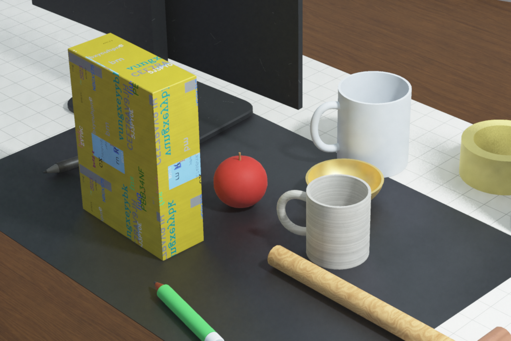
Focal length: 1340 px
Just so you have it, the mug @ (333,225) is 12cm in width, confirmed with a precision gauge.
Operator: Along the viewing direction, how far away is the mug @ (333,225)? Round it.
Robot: 165cm.
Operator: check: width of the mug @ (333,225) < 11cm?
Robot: No.
